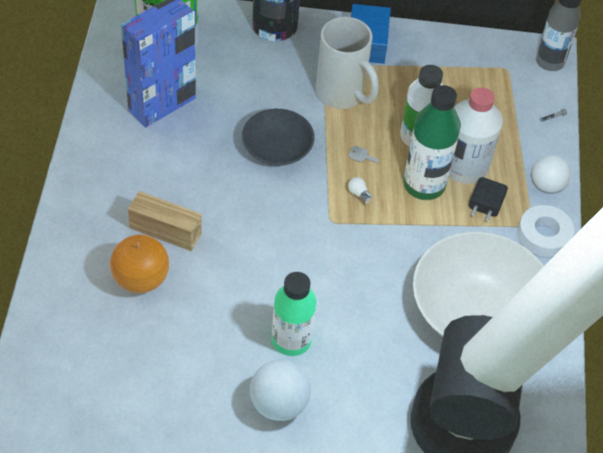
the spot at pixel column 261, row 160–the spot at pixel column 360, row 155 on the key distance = 0.14m
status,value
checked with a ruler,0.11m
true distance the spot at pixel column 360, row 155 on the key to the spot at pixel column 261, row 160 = 0.11m
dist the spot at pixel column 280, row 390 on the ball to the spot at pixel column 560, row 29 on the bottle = 0.54m
